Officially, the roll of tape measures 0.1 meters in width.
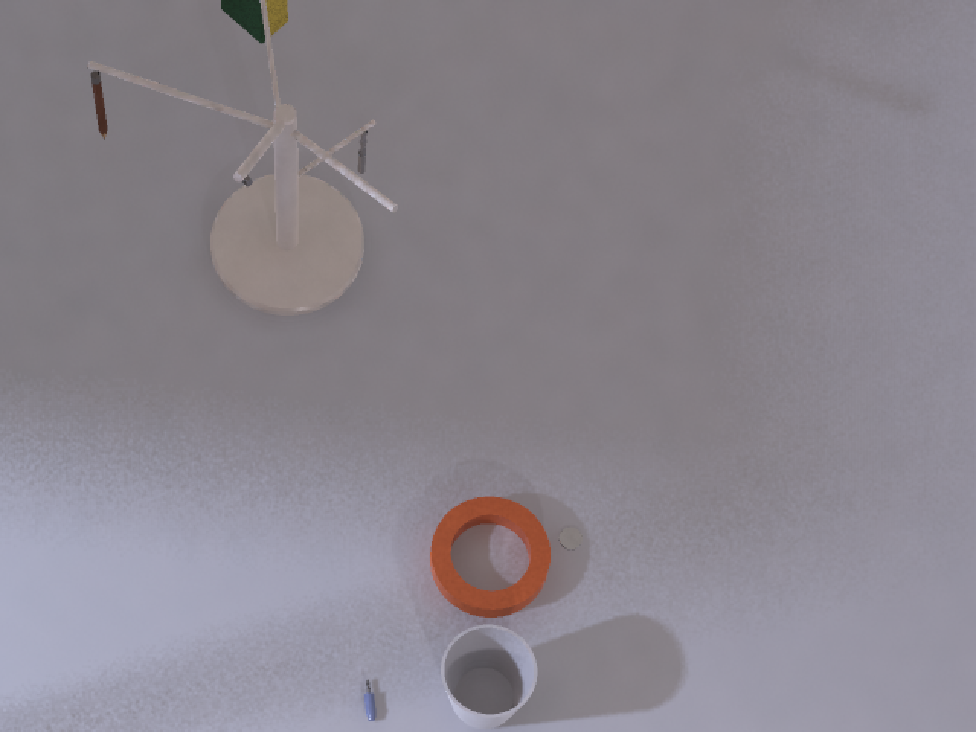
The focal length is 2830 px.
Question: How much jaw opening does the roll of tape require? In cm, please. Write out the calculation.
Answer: Actual size ≈ 10.0 cm (as stated)
No estimate is needed, so the answer is 10.0 cm.
